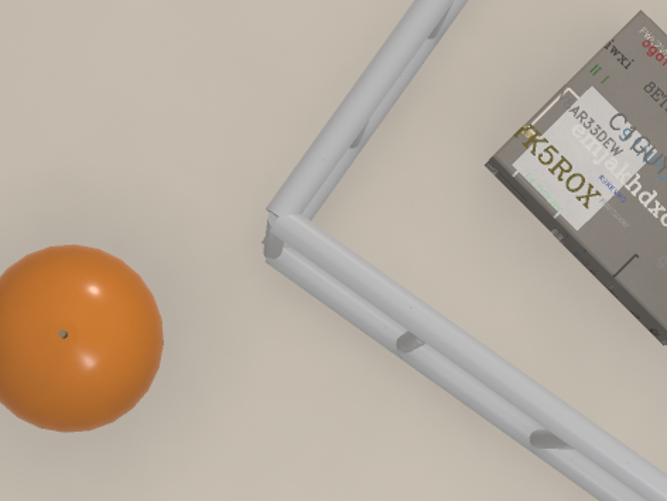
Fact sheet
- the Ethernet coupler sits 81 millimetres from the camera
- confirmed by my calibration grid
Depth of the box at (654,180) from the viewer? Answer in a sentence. The camera is separated from the box at (654,180) by 844 millimetres.
